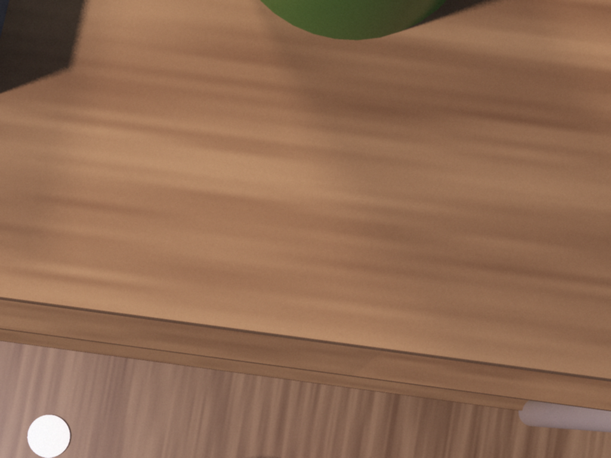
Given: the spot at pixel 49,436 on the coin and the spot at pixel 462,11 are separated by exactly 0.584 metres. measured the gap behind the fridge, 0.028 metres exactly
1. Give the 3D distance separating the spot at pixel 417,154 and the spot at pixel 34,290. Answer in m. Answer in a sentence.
It comes to 0.091 metres.
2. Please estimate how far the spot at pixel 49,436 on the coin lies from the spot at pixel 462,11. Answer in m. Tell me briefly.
Using the given value, 0.584 metres.
